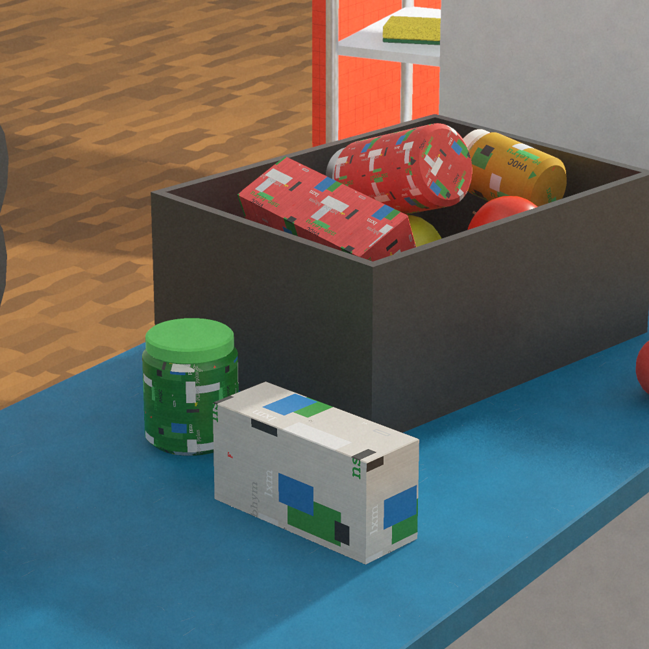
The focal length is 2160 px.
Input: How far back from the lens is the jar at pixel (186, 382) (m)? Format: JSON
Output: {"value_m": 1.88}
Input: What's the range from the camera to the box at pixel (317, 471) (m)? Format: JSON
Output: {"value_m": 1.73}
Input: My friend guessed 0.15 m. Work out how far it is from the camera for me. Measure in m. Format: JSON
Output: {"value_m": 1.73}
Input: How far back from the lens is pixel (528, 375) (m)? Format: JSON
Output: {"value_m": 2.07}
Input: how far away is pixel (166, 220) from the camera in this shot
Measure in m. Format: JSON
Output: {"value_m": 2.07}
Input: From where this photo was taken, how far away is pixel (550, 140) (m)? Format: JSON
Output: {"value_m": 2.49}
